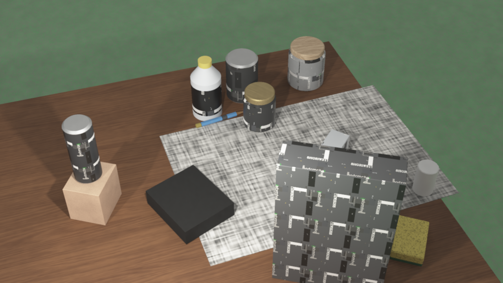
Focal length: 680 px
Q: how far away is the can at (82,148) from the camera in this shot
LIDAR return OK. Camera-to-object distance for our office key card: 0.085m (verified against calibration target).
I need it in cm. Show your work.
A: Real size ≈ 5.3 cm
Edges: (68, 152), (97, 145)
Size in pixels = √((97 - 68)² + (152 - 145)²) = 30 px
Depth = focal length · real size / size in pixels = 680 · 5.3 / 30 = 120.1 cm
